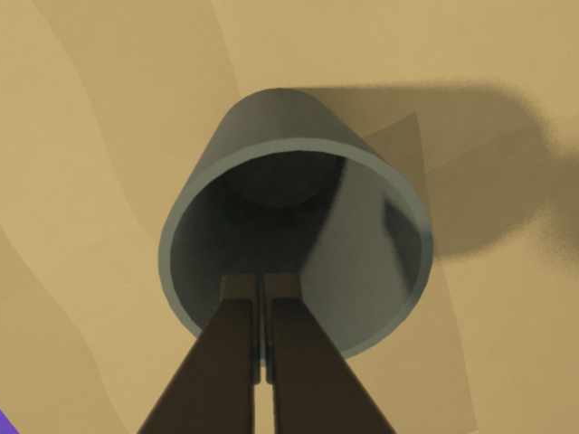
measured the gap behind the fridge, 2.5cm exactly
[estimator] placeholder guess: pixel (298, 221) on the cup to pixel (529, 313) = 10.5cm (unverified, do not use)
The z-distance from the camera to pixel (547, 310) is 25.8cm.
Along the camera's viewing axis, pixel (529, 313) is 25.8cm out.
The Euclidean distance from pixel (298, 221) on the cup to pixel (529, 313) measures 12.2cm.
